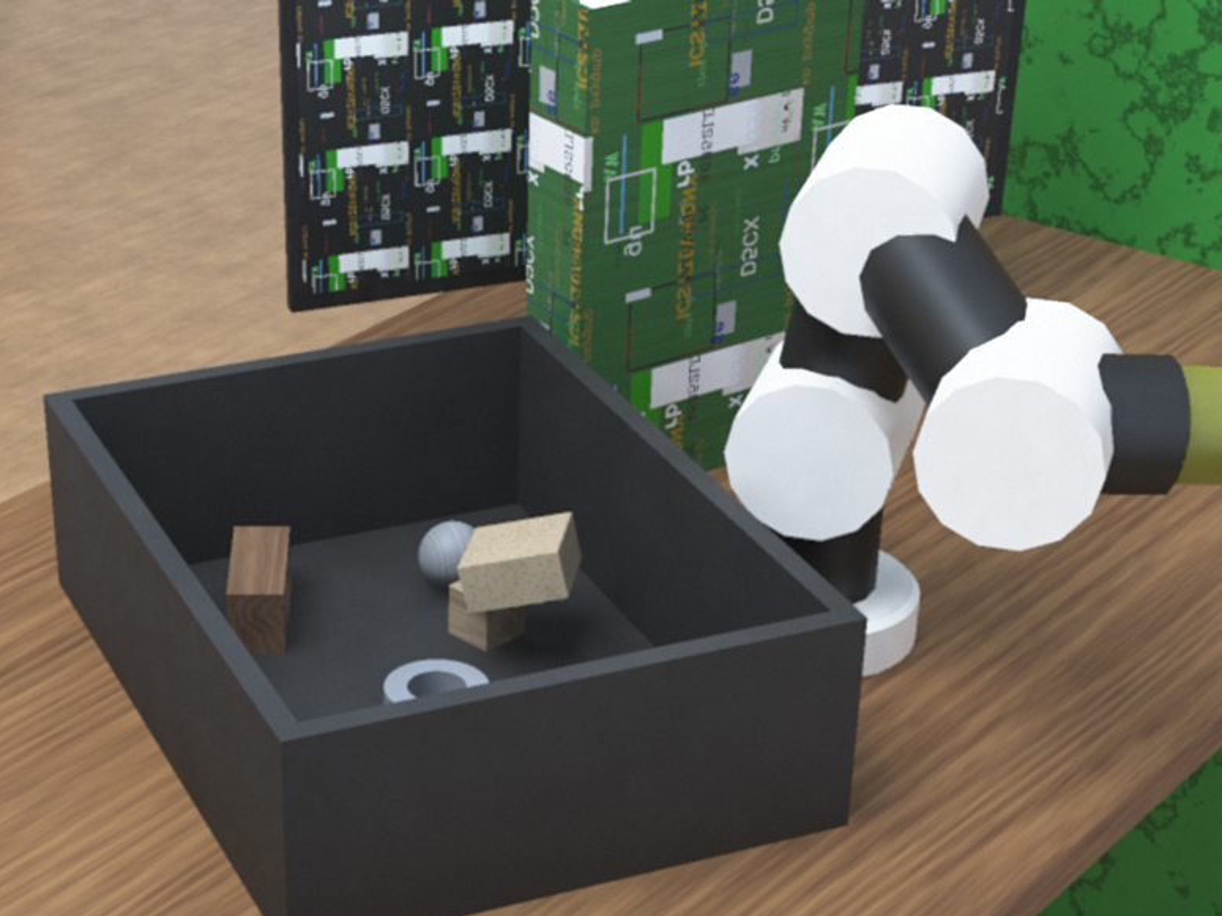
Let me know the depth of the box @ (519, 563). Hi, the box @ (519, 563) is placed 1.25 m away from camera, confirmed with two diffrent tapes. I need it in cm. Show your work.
Distance ≈ 125.0 cm (your figure)
Answer: 125.0 cm
